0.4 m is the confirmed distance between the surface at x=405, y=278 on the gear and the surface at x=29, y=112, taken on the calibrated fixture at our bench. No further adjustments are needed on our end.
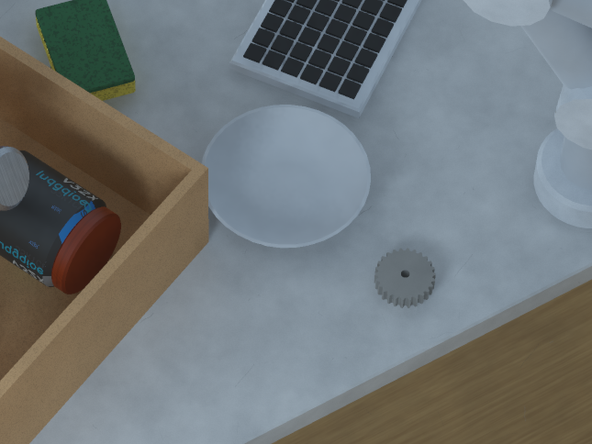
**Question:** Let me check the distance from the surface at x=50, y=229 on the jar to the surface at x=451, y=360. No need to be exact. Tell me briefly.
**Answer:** Straight line: 1 m.

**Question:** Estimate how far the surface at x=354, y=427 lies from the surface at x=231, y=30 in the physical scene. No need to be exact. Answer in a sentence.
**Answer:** I get 0.7 m.

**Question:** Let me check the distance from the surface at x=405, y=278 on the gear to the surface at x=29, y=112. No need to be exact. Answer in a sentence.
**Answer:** It comes to 0.4 m.

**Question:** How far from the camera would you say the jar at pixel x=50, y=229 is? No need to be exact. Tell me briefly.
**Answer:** Depth: 2.5 m.

